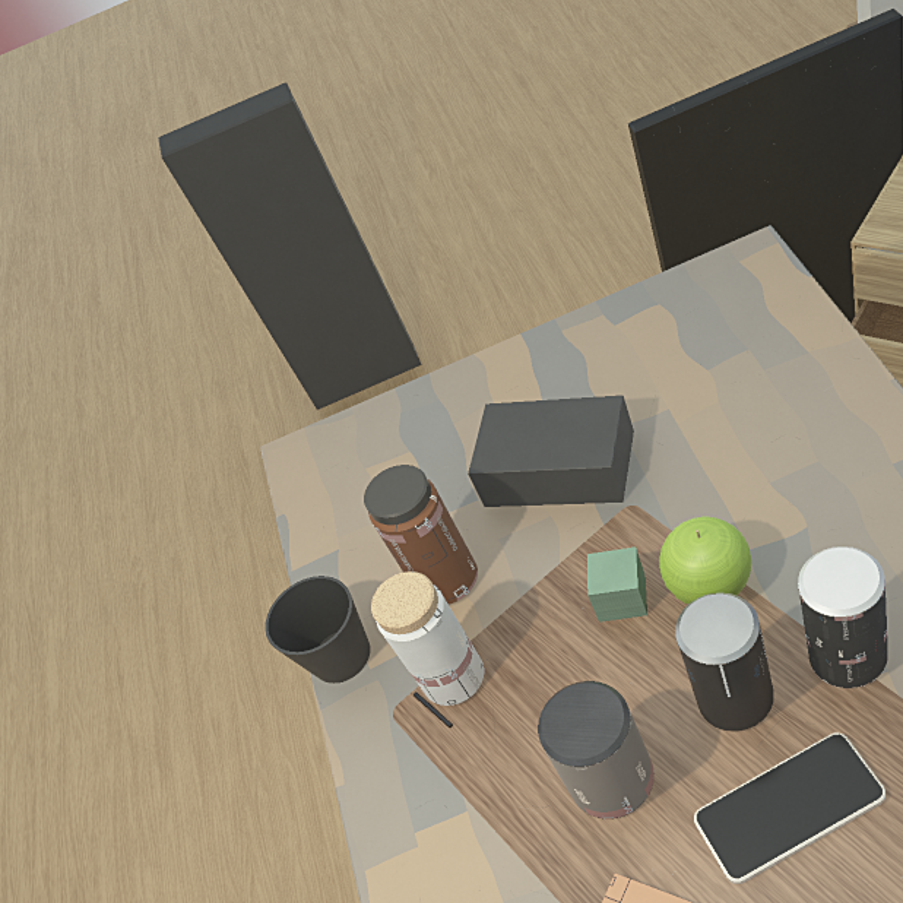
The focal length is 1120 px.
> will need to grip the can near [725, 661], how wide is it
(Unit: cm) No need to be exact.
6
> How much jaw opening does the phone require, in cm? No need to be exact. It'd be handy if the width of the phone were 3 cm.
7
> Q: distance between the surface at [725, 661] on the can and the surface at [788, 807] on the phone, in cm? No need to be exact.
14
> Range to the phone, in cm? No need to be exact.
89
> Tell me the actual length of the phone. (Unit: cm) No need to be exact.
14
